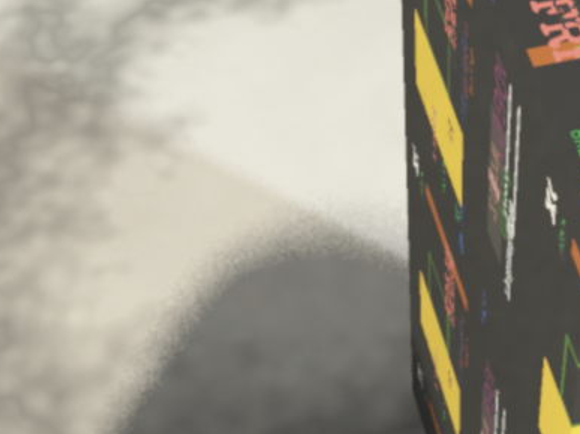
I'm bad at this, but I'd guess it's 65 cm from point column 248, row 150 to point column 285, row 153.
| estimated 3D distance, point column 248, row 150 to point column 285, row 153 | 1 cm. |
